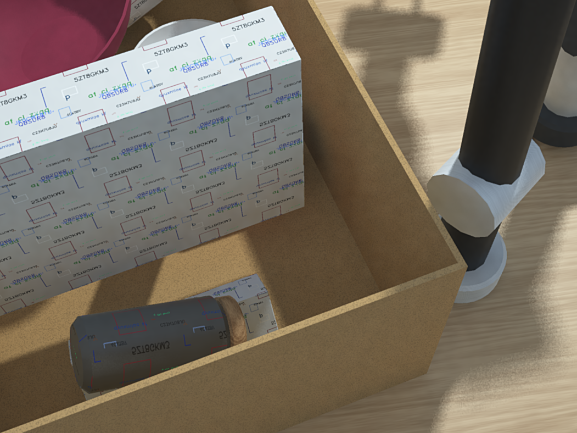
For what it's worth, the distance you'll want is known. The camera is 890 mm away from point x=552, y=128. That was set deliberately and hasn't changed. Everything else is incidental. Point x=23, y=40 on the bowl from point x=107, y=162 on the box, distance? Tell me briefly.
I get 285 mm.

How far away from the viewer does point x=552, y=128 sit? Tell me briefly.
That's given as 890 mm.

